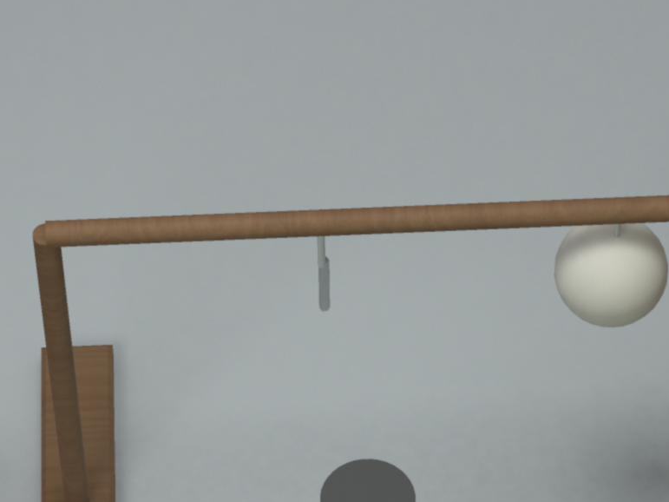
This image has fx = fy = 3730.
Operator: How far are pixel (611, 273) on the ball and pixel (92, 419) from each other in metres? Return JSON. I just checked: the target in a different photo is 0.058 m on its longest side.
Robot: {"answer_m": 0.266}
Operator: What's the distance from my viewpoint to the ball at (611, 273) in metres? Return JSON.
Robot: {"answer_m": 1.387}
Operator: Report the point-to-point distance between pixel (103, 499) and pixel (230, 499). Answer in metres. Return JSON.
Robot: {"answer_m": 0.053}
